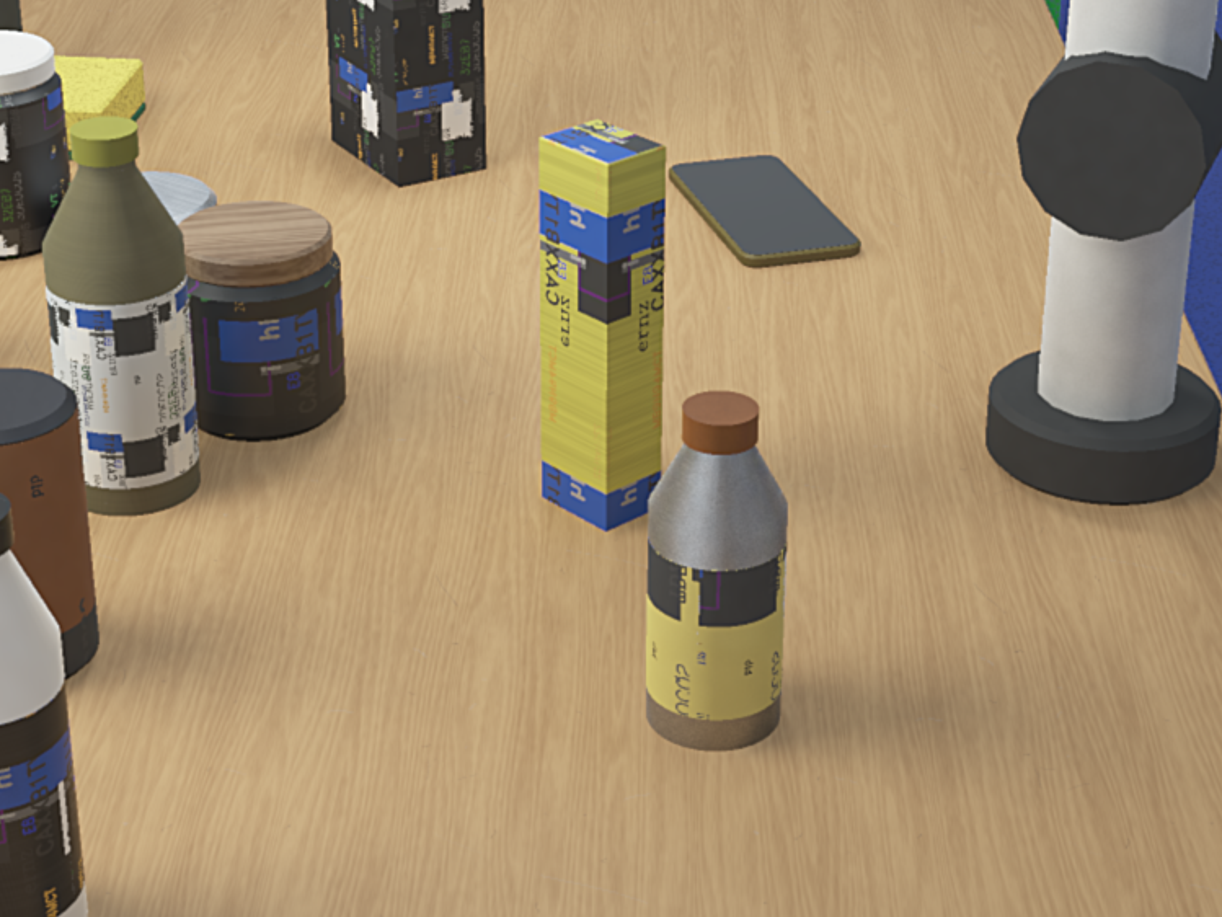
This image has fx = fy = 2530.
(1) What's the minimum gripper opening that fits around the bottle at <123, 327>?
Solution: That'd be about 0.062 m.
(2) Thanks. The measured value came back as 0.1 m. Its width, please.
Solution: 0.1 m
